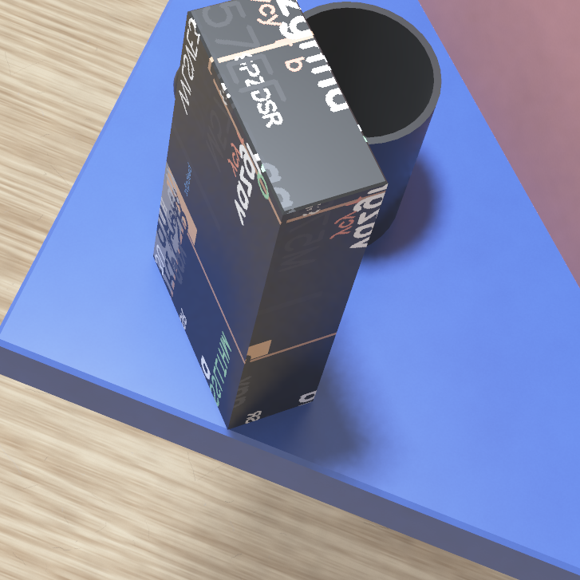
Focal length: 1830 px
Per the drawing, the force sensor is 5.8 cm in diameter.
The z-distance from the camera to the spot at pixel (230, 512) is 170.8 cm.
